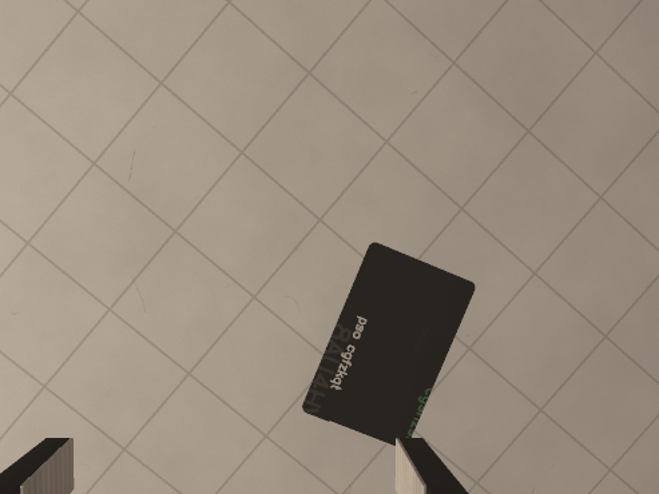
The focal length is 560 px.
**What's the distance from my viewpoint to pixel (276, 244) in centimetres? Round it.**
26

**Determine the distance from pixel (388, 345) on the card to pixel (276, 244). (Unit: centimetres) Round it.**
7

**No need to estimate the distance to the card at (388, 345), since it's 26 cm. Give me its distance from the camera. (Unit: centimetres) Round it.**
26

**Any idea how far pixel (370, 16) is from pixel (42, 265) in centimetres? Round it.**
18

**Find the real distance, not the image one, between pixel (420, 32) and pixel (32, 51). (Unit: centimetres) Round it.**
17

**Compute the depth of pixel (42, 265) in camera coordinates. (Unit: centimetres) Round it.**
24

